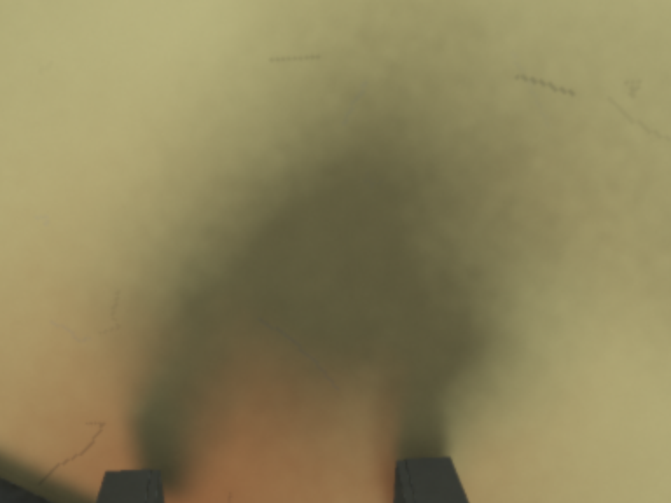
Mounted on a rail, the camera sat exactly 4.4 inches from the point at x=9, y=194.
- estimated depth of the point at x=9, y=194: 4.4 inches
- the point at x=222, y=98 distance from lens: 4.1 inches
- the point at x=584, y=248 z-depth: 4.5 inches
